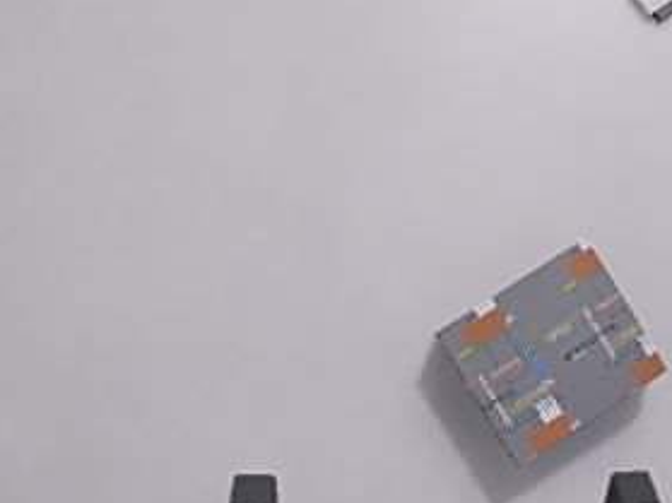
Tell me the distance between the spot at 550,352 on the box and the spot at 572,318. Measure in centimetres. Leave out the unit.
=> 2.1
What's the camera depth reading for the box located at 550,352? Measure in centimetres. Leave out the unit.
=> 40.4
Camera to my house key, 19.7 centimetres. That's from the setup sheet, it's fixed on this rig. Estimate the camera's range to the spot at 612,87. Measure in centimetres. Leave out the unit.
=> 45.7
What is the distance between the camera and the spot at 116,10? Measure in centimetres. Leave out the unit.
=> 50.4
